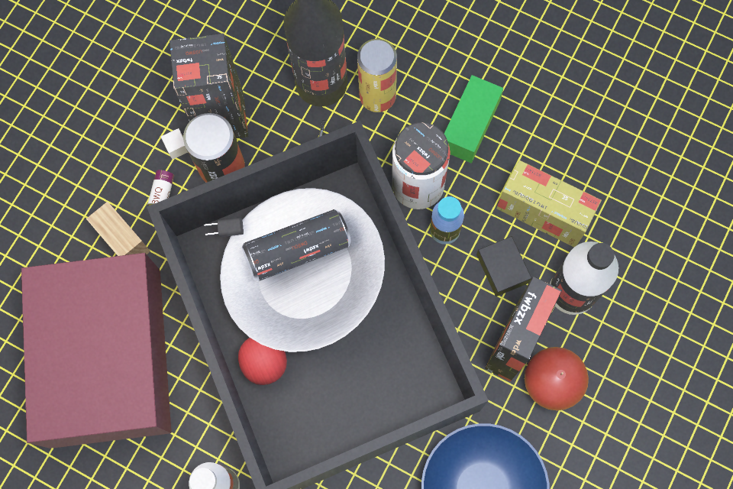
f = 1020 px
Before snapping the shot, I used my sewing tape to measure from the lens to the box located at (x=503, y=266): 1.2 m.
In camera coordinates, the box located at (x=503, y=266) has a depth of 1.2 m.
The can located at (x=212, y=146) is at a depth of 1.16 m.
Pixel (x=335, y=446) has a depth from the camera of 1.17 m.
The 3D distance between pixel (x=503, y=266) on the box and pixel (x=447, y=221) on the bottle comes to 0.1 m.
